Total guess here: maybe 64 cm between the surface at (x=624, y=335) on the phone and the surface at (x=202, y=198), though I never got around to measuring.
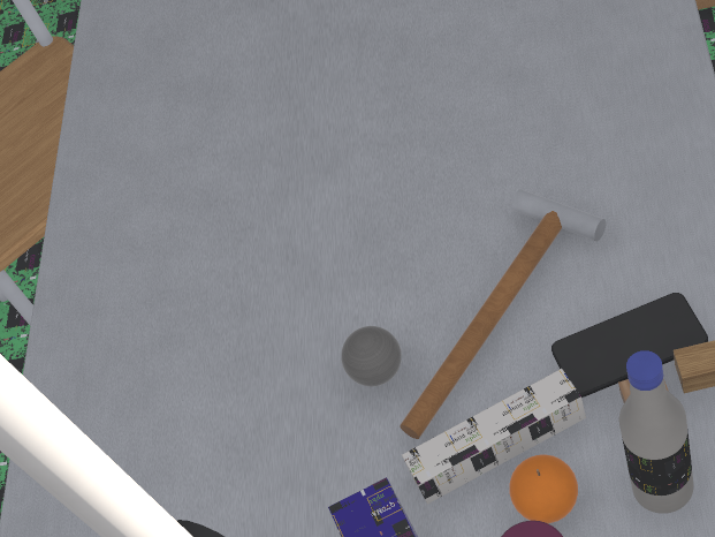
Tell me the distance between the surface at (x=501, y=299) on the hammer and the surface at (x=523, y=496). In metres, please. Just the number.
0.26
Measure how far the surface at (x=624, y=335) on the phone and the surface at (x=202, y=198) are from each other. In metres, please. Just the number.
0.59
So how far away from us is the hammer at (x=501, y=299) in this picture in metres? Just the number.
1.42
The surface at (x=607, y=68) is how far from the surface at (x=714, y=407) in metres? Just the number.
0.5
